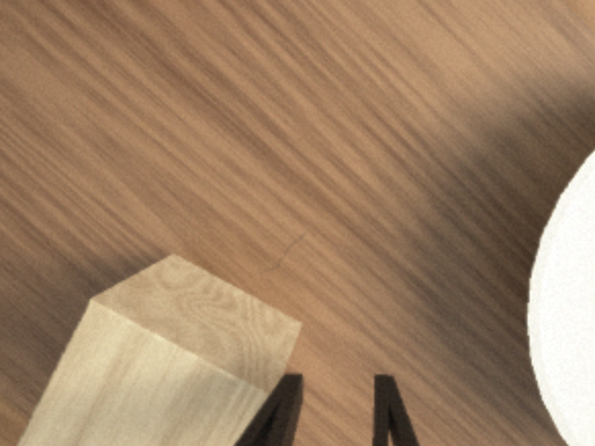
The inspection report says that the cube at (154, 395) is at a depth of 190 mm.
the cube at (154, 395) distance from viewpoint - 190 mm
